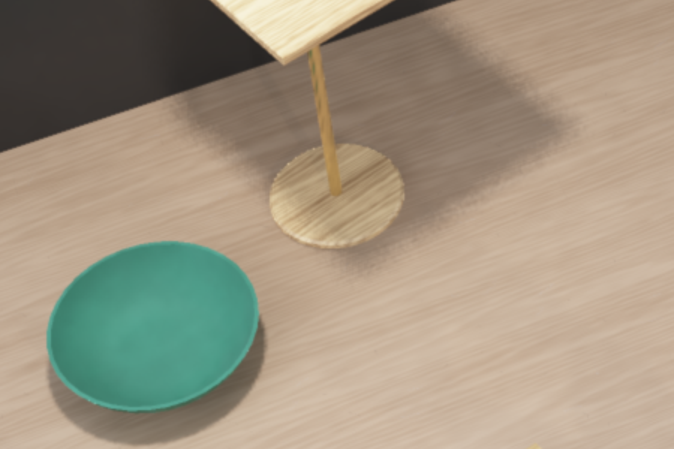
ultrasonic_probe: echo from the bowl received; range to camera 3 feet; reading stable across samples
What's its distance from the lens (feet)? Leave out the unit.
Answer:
3
